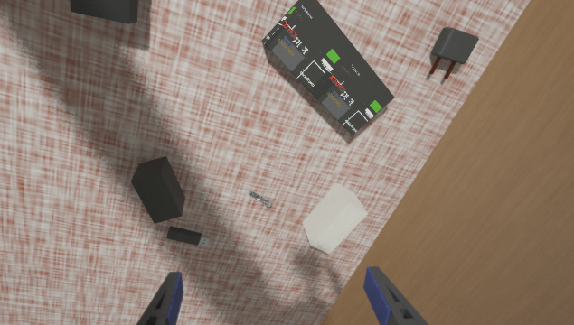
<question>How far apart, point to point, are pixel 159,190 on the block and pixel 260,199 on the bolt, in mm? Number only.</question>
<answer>122</answer>
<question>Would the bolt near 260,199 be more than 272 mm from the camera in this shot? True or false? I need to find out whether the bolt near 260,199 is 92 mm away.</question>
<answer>True.</answer>
